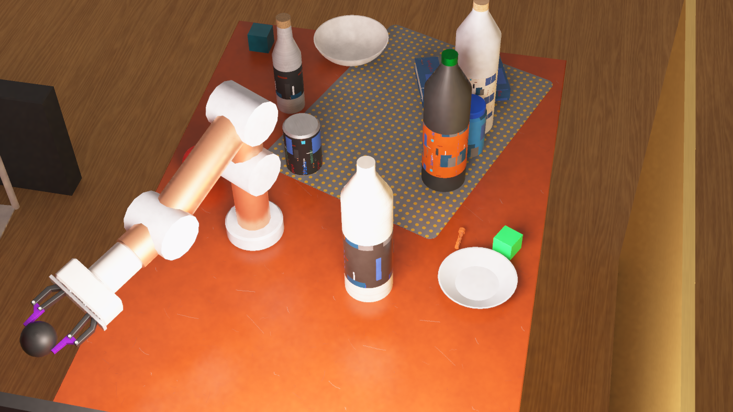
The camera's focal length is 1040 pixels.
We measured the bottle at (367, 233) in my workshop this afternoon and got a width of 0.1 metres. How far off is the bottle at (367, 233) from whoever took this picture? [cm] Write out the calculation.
True size = 10.0 cm (your figure)
Endpoints: (342, 229), (392, 229)
Size in the image = 392 - 342 = 50 px
Depth = focal length * true size / size in the image = 1040 * 10.0 / 50 = 208.0 cm
